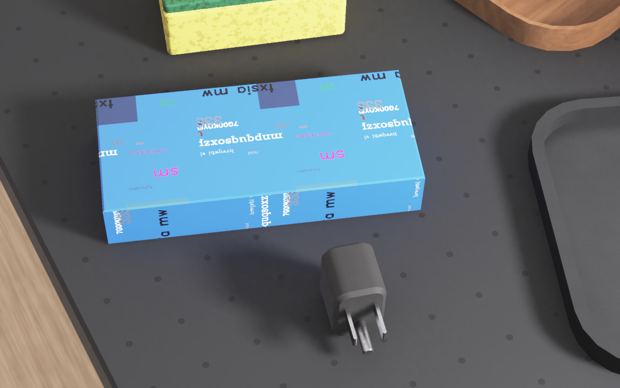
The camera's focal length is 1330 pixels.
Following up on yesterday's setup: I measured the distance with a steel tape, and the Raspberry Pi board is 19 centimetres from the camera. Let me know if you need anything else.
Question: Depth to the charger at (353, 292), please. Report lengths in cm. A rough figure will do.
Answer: 55 centimetres

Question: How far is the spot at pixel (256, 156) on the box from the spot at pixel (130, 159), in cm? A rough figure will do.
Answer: 6 centimetres

